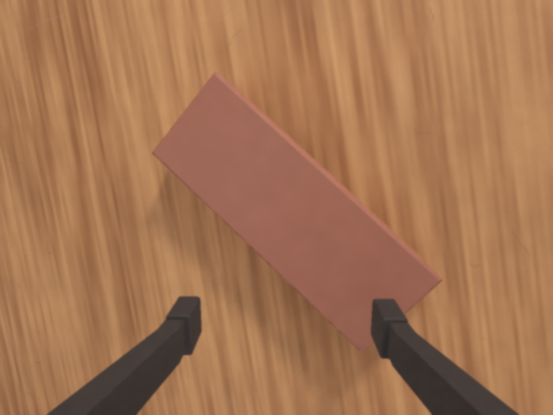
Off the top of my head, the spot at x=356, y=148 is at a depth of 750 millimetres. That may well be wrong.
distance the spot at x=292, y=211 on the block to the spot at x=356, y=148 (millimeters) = 43
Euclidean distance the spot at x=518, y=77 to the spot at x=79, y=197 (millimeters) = 211
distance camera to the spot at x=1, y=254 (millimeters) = 204
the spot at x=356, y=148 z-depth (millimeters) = 162
